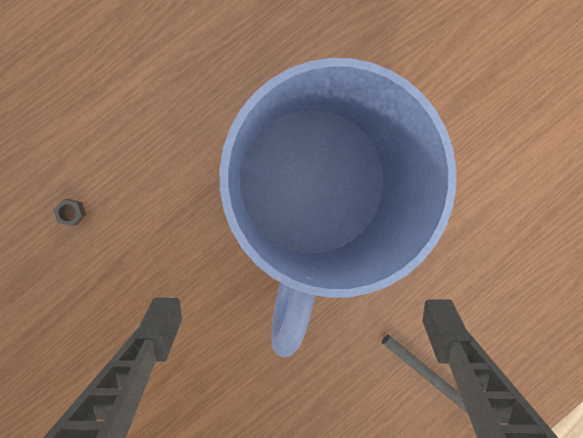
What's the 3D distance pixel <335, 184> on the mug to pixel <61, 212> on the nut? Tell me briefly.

About 5.8 inches, straight-line.

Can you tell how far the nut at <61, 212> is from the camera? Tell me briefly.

9.3 inches, roughly.

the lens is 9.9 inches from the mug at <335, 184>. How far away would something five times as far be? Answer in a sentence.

Going by the figure you gave, it's 49.5 inches.

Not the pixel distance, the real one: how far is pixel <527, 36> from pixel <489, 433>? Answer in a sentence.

It comes to 9.9 inches.

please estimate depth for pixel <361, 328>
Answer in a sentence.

The camera is 10.3 inches from pixel <361, 328>.

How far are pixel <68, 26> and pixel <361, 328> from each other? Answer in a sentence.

I get 9.3 inches.

